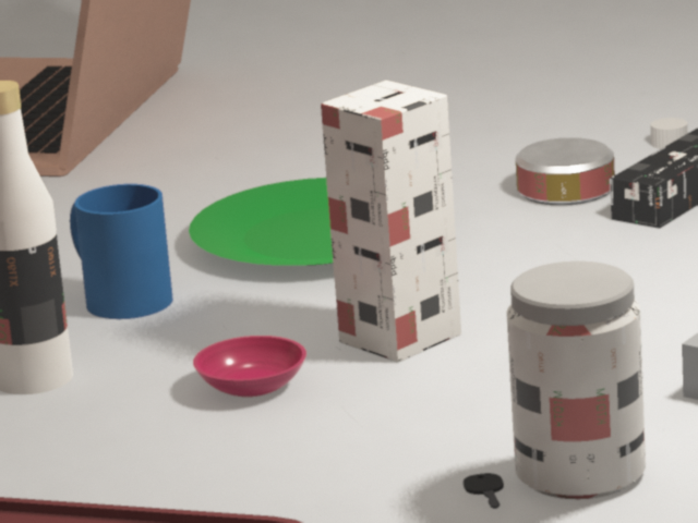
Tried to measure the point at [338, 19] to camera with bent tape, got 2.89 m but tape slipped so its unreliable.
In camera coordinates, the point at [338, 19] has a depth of 2.93 m.
